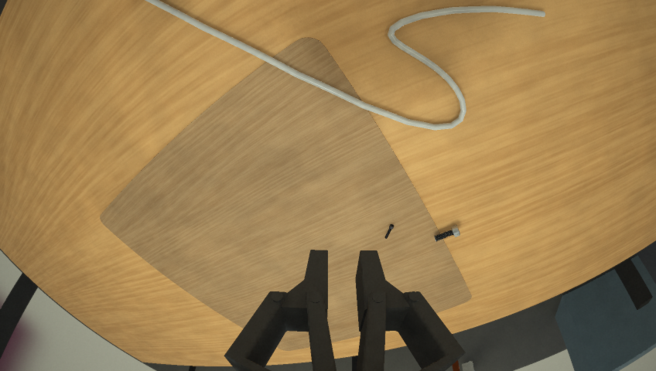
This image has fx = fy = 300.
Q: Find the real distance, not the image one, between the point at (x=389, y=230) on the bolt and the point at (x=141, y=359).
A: 0.937 m.
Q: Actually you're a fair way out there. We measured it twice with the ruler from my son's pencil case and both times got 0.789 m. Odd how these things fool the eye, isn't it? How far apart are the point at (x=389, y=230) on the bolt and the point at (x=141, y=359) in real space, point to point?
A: 0.789 m.
